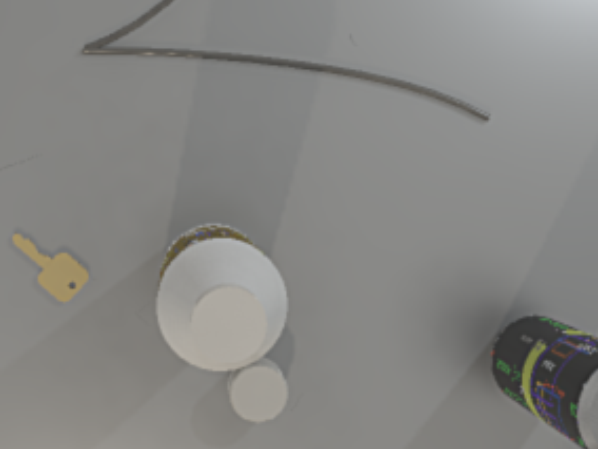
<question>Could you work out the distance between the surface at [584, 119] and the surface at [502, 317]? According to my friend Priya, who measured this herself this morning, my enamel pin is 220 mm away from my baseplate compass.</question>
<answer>129 mm</answer>
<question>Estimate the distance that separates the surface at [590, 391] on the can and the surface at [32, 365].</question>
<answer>299 mm</answer>
